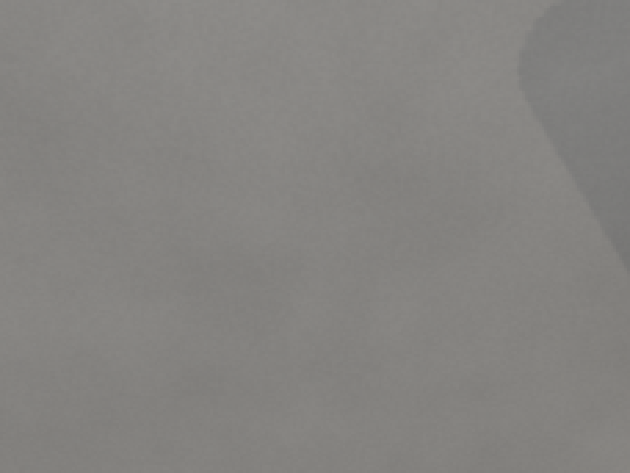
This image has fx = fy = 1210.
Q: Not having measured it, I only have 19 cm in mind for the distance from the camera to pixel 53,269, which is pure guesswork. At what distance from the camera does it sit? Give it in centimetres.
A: Roughly 18.3 cm
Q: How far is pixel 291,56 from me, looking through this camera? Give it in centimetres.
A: Roughly 15.9 cm
